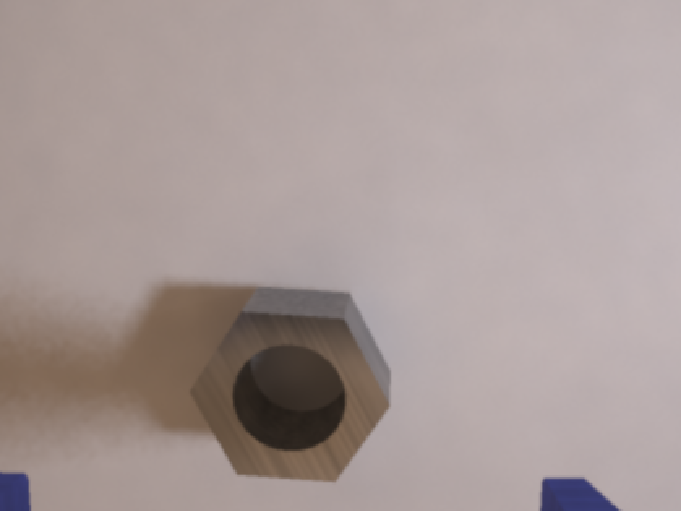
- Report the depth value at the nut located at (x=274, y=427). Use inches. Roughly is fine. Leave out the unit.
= 6
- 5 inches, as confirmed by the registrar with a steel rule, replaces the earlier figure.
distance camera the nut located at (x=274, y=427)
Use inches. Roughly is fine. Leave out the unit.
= 5
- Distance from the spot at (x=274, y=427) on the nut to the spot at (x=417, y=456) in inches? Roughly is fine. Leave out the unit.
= 1
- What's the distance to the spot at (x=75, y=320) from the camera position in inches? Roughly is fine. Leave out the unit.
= 5
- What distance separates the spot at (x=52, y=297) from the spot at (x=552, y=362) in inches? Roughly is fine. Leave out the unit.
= 4
